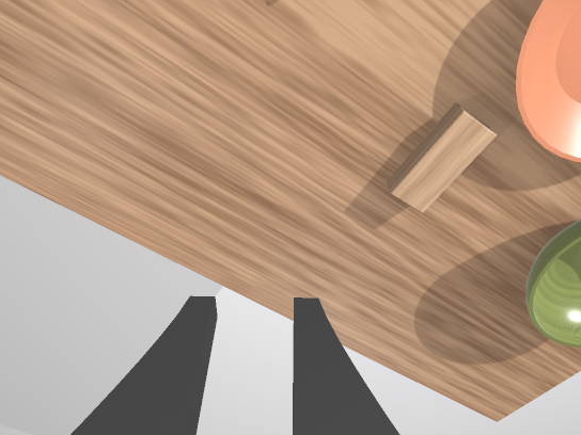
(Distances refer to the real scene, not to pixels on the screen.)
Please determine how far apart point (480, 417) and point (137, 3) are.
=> 209.5 centimetres
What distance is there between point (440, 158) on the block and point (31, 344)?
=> 180.7 centimetres
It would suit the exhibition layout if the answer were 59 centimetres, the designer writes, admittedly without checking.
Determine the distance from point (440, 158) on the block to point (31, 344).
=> 180.7 centimetres
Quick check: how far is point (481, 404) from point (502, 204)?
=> 25.1 centimetres
